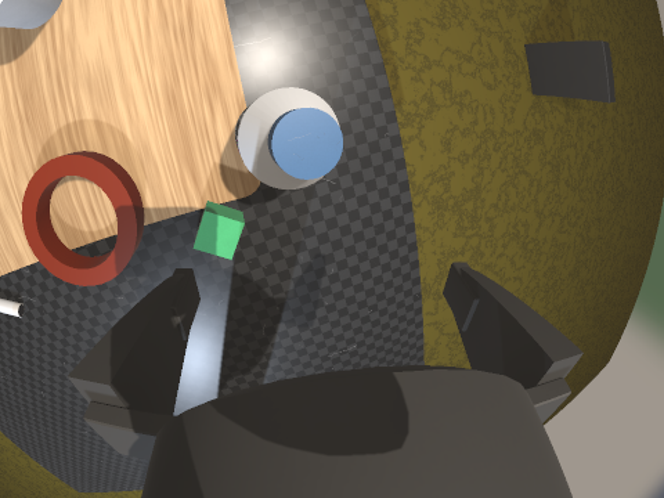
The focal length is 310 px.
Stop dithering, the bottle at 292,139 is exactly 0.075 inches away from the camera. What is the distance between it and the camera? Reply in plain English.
0.075 inches can't be right. It looks like about 5 inches.
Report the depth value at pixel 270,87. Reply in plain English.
The depth is 8 inches.
